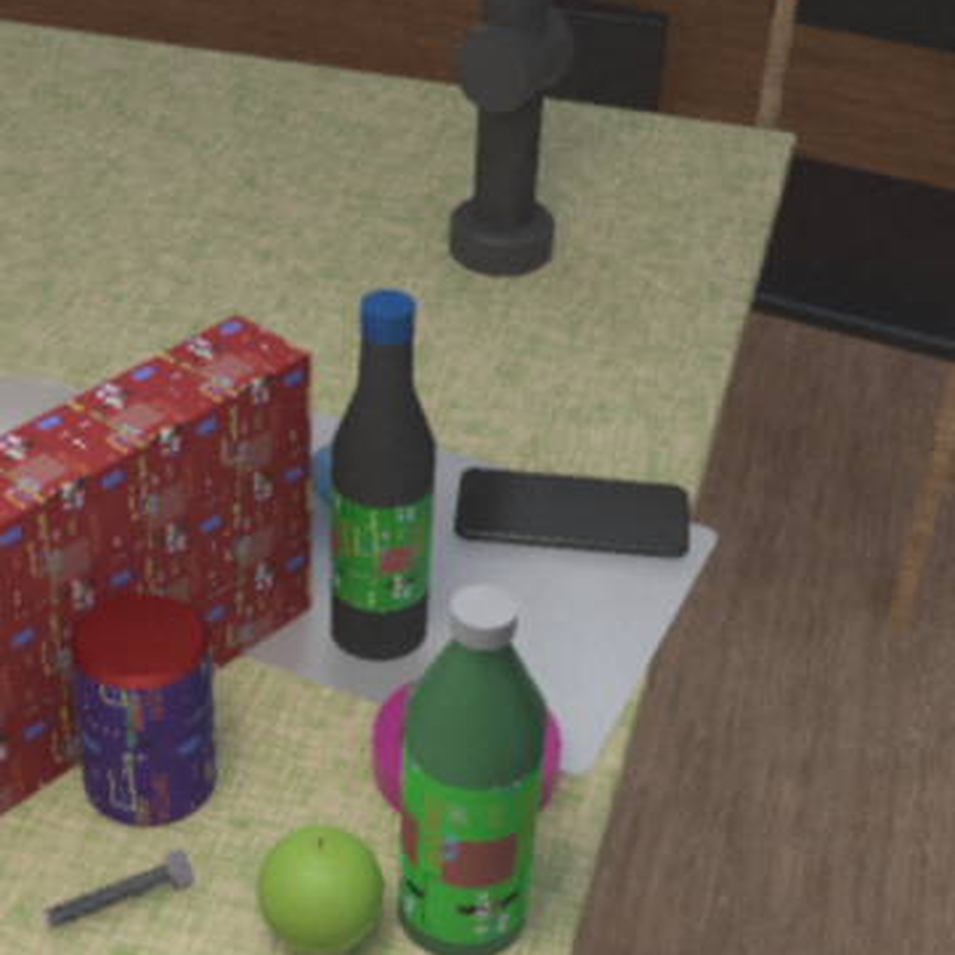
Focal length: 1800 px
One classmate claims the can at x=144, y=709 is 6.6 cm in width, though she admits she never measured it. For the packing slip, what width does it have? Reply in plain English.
Probably around 7.1 cm.

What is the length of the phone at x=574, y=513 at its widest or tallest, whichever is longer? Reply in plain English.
It's 15.1 cm long.

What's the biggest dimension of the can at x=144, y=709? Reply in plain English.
Around 12.4 cm long.

